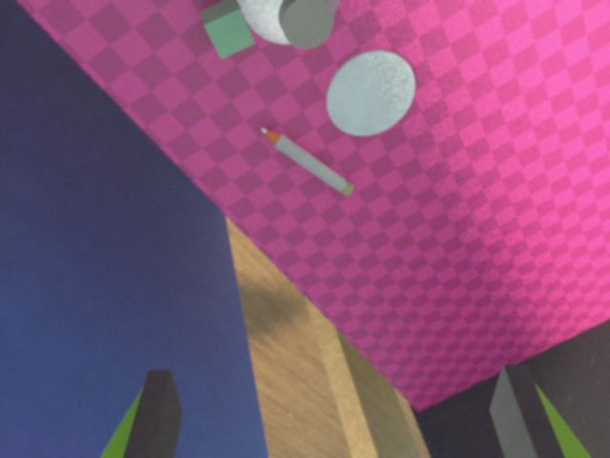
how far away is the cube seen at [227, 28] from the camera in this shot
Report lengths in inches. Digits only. 17.2
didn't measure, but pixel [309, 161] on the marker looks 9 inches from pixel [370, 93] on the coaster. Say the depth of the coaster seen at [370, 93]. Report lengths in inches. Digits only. 21.1
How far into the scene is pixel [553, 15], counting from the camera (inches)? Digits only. 20.9
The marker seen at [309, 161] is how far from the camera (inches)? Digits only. 22.2
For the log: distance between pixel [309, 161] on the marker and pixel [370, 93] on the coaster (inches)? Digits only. 3.6
